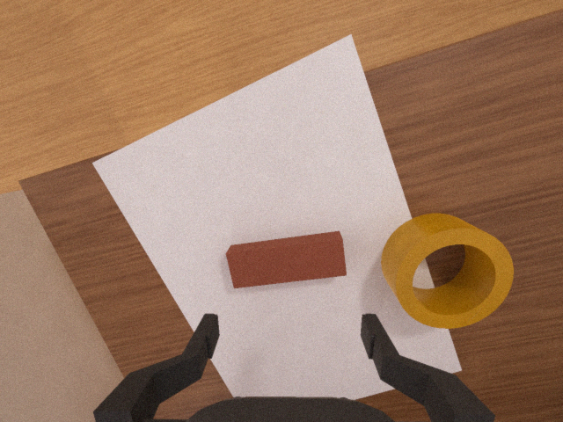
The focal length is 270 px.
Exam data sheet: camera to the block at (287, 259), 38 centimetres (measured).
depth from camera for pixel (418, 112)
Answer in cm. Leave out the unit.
35
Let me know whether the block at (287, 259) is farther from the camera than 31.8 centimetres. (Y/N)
Y.
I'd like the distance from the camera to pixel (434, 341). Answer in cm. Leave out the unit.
44
